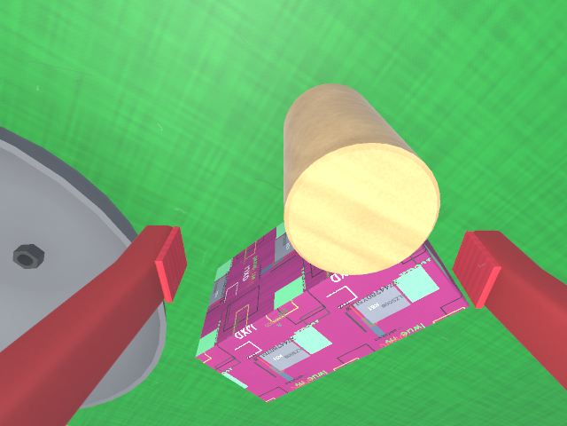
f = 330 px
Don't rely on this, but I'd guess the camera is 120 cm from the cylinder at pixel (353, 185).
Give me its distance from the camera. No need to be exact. Roughly 9 cm
